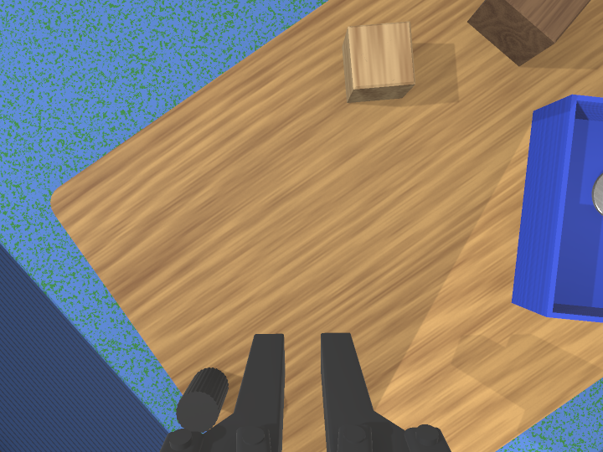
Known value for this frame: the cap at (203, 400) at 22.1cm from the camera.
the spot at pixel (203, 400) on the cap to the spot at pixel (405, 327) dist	11.1cm
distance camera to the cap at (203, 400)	22.1cm
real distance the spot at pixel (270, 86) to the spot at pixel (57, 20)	11.8cm
